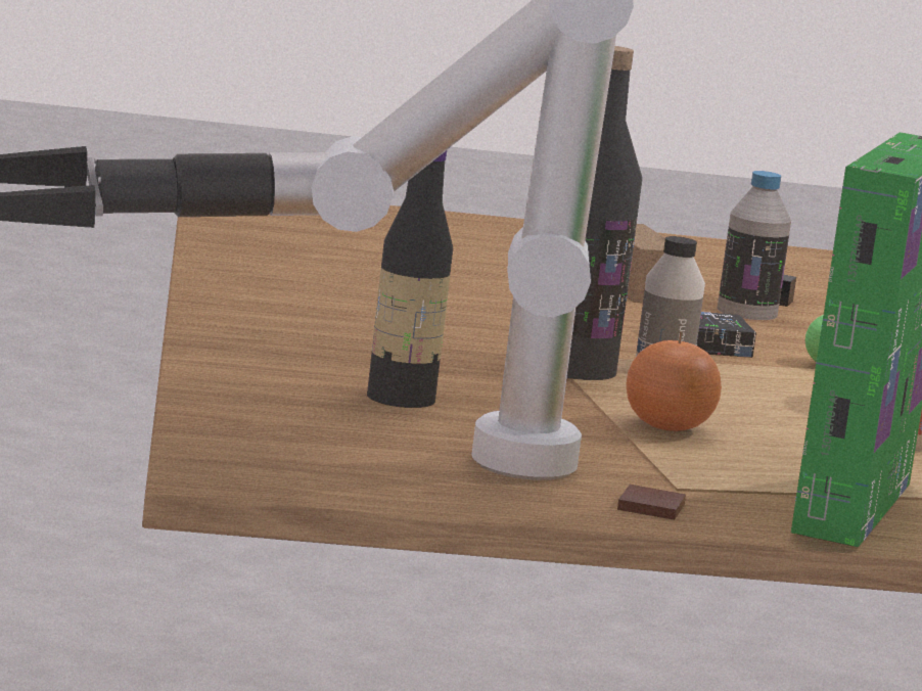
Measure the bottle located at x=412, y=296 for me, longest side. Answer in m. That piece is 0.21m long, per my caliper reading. 0.21m
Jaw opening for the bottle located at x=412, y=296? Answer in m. approximately 0.06m
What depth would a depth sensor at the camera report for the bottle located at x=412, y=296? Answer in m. approximately 2.55m
